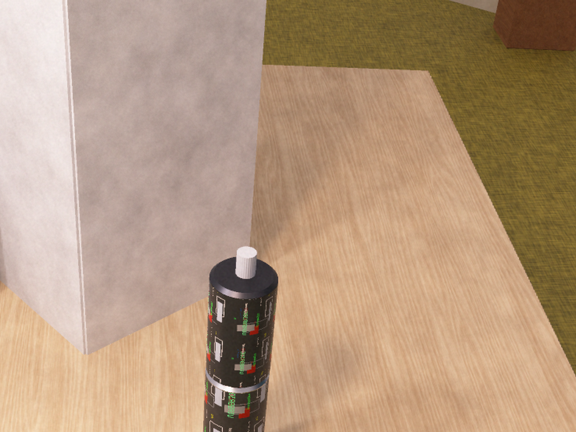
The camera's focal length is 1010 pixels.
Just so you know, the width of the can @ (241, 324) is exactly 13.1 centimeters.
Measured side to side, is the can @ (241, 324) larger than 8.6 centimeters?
Yep.
